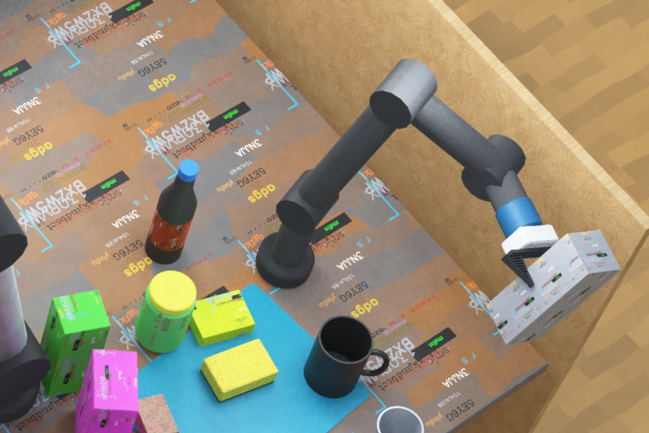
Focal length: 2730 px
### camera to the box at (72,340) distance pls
about 4.05m

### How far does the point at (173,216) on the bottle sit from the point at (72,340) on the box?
about 0.3m

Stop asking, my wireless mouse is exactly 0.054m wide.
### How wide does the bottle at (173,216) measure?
about 0.06m

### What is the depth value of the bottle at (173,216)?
about 4.24m

